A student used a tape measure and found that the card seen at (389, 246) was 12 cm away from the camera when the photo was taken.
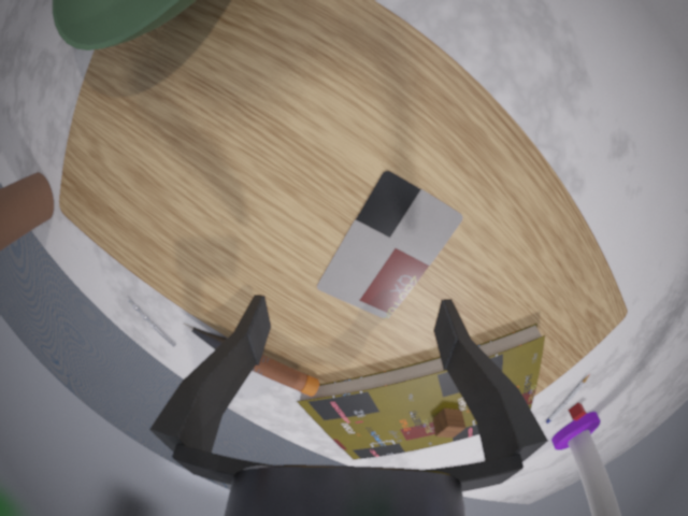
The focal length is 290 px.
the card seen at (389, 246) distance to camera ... 12 cm
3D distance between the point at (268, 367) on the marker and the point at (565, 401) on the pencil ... 25.3 cm
